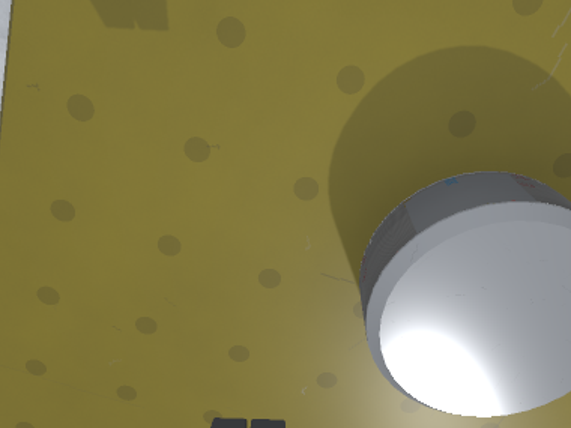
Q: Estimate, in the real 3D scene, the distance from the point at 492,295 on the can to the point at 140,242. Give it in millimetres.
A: 126
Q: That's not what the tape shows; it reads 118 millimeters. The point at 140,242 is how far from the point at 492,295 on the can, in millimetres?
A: 118
